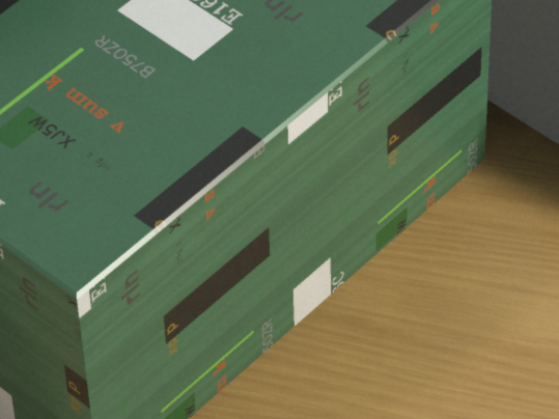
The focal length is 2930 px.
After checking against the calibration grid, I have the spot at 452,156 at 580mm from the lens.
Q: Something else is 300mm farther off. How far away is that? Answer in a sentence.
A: It works out to 880mm.
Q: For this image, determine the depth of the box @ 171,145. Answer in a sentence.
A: It's 518mm away.
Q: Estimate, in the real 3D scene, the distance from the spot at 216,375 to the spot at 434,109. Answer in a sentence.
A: I get 67mm.
